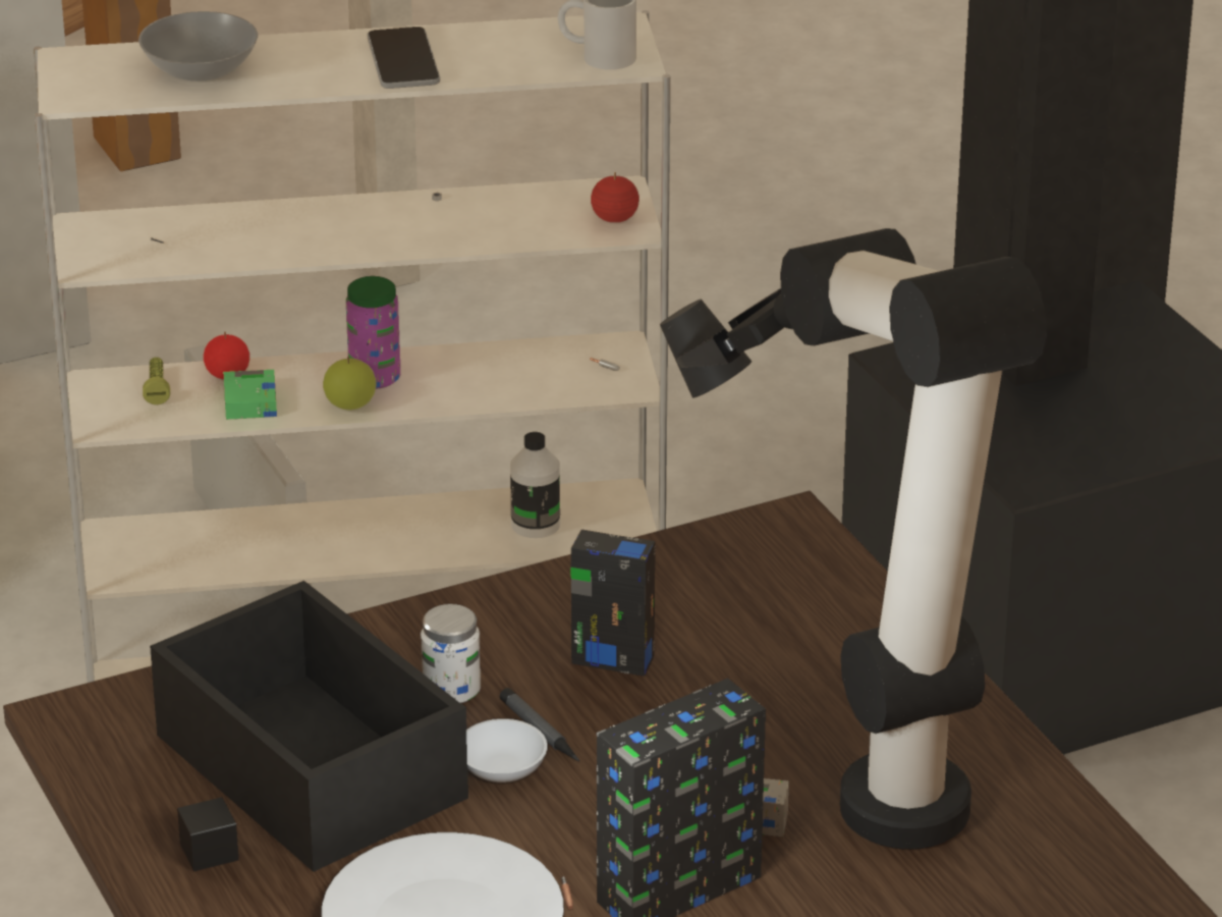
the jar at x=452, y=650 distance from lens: 13.3 feet
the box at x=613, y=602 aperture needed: 0.3 feet
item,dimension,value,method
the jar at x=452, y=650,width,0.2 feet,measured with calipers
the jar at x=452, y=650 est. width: 0.2 feet
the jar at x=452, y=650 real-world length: 0.3 feet
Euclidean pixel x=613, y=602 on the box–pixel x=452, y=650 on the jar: 0.6 feet
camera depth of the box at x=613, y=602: 13.1 feet
